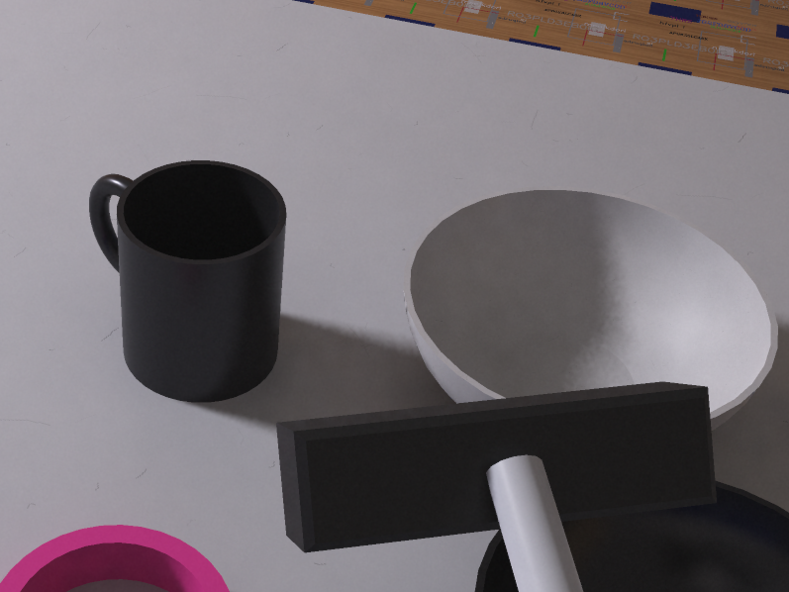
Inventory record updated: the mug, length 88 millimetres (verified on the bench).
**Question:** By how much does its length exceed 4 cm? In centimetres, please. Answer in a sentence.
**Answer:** Going by the figure you gave, it's 4.8 cm.

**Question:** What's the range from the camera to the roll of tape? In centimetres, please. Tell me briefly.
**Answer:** Depth: 41.9 cm.

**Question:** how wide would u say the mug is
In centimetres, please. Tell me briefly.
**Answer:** 5.8 cm wide.

